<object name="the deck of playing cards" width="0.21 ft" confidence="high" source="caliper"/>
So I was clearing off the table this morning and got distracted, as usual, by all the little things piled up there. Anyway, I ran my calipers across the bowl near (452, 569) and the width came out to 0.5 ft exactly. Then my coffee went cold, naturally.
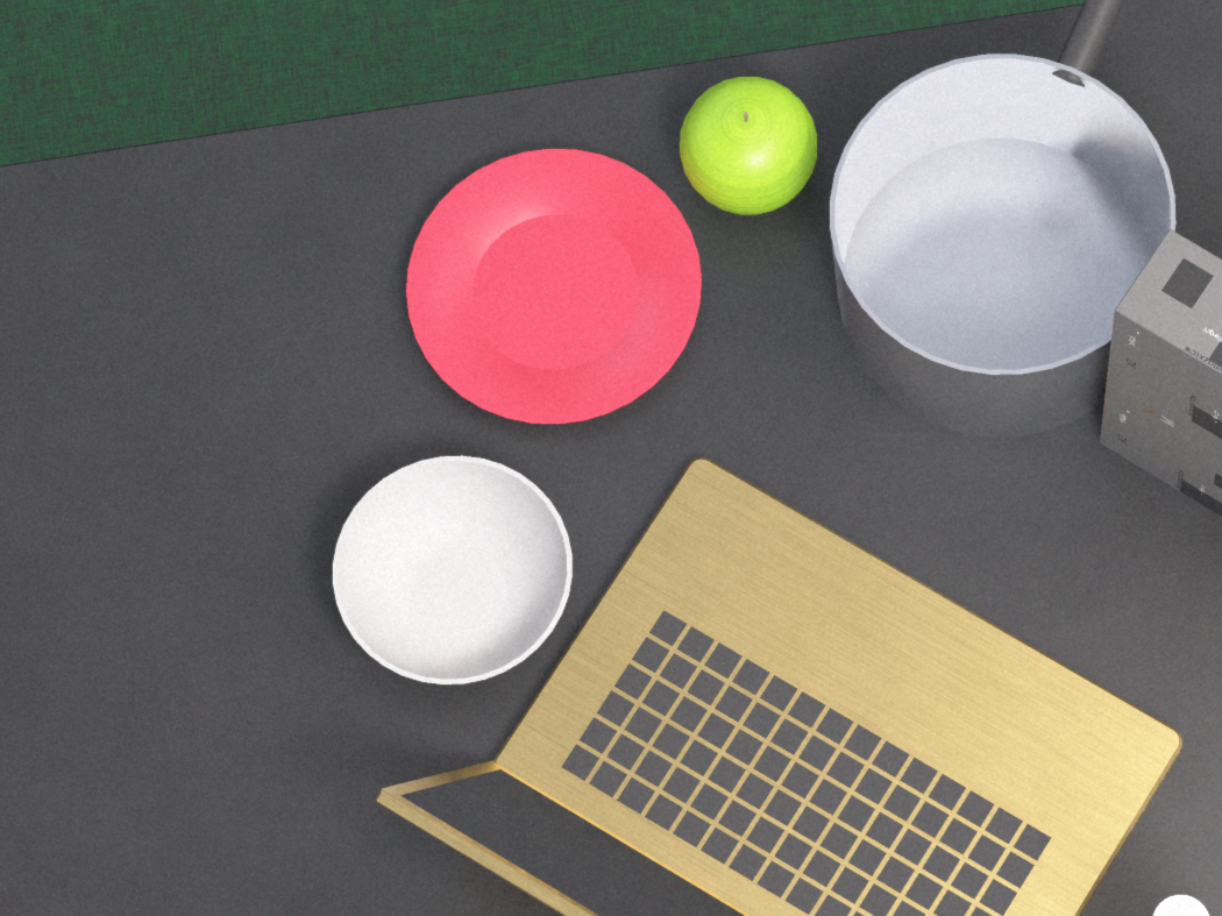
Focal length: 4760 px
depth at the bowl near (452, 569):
10.1 ft.
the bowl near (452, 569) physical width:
0.5 ft.
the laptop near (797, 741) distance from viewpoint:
9.9 ft.
